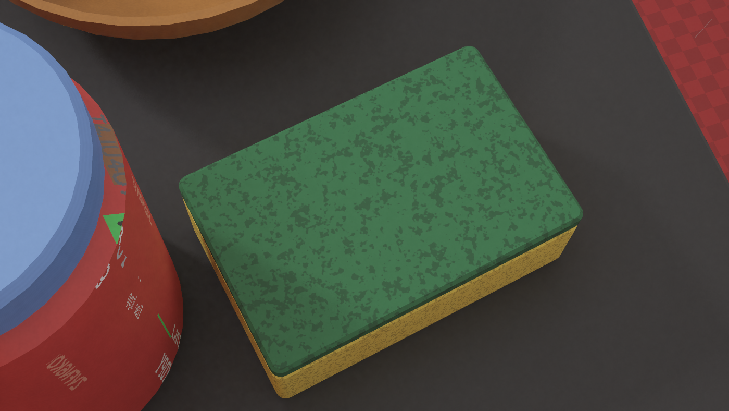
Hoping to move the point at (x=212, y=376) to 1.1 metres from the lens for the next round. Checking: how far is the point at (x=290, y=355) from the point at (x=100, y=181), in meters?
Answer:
about 0.08 metres
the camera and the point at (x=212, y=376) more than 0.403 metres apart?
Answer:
no
